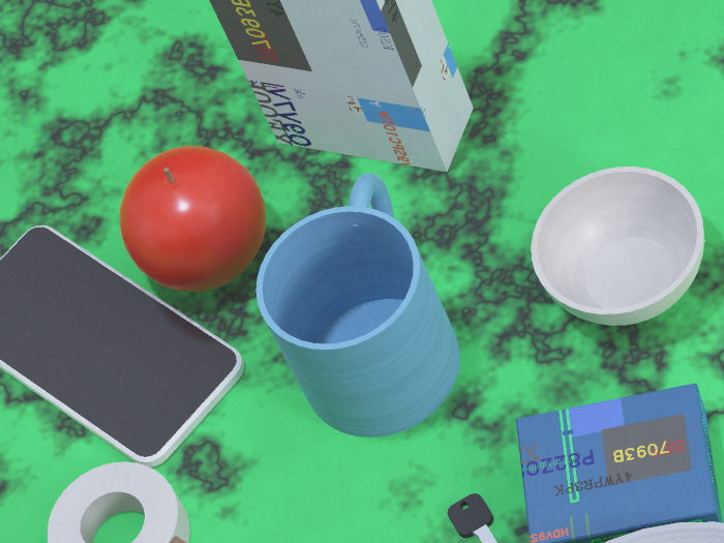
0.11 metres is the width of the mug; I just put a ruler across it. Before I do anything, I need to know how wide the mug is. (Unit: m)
0.11 metres.

